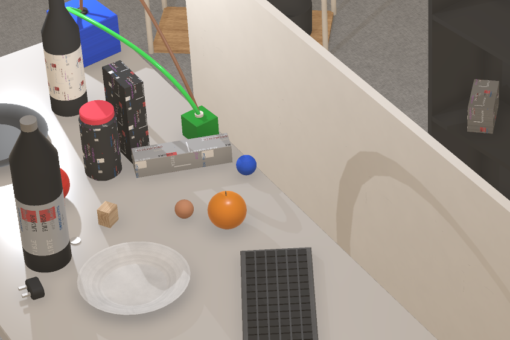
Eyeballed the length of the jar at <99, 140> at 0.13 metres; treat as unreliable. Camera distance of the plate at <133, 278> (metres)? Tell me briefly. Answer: 3.46 metres from the camera.
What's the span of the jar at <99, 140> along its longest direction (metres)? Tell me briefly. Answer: Roughly 0.16 metres.
